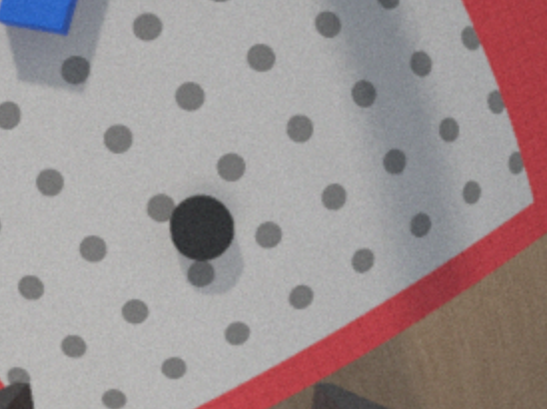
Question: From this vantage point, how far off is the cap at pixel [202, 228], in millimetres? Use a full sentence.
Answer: The cap at pixel [202, 228] sits 297 millimeters from the camera.

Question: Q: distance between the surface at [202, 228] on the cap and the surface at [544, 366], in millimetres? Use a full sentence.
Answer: Going straight from the surface at [202, 228] on the cap to the surface at [544, 366] covers 1863 millimeters.

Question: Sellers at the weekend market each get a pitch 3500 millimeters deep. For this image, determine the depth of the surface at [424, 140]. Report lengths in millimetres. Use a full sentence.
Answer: The surface at [424, 140] has a depth from the camera of 338 millimeters.

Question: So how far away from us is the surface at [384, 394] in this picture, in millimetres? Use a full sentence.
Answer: The camera sees the surface at [384, 394] at a depth of 1468 millimeters.

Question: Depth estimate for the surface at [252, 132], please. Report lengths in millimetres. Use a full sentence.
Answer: The surface at [252, 132] has a depth from the camera of 308 millimeters.

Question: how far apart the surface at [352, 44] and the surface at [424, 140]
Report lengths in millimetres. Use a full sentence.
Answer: A string stretched from the surface at [352, 44] to the surface at [424, 140] would measure 85 millimeters.

